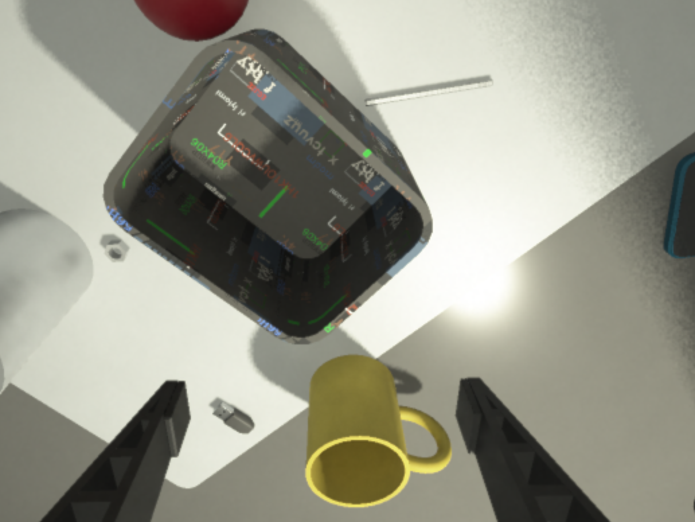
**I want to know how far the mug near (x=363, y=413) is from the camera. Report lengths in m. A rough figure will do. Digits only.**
0.31

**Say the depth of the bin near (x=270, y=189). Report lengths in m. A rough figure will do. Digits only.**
0.3

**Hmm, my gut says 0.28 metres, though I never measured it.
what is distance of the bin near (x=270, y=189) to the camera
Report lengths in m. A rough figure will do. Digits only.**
0.3

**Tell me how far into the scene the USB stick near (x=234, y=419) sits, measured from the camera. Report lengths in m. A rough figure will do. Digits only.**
0.38

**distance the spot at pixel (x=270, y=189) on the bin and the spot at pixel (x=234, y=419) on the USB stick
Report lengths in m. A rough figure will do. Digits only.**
0.19

